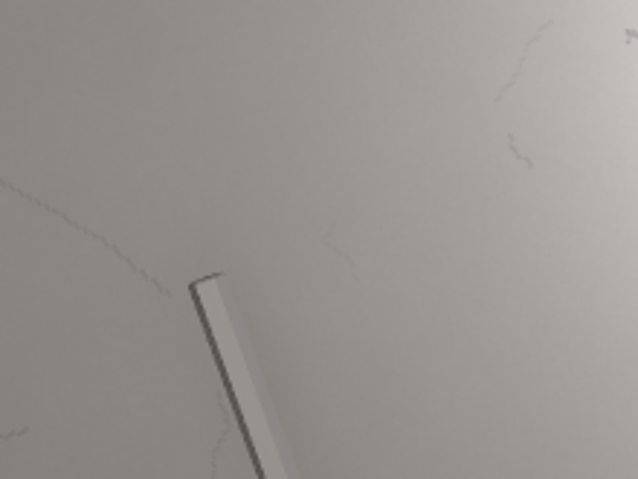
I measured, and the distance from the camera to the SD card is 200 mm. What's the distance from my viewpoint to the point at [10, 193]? 181 mm.
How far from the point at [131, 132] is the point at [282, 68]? 21 mm.
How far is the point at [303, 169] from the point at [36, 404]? 46 mm.
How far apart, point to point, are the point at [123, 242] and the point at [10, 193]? 16 mm.
